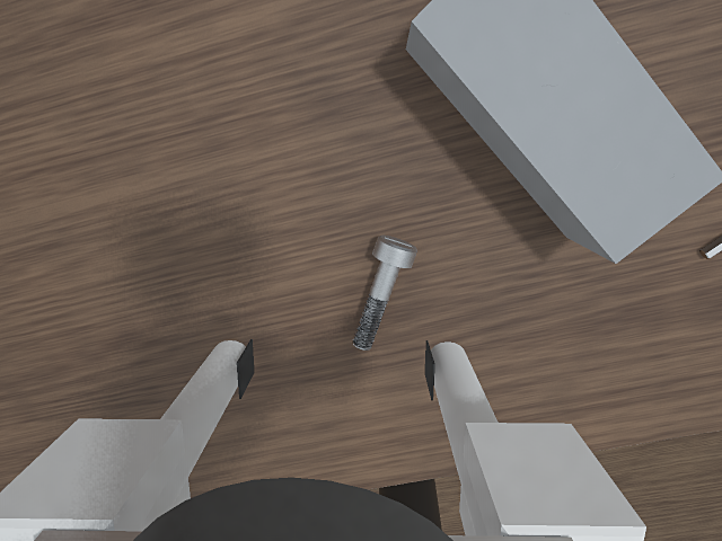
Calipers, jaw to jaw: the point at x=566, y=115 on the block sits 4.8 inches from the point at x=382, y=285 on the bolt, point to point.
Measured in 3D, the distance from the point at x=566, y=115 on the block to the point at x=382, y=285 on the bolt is 4.8 inches.
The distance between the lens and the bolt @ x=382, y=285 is 10 inches.
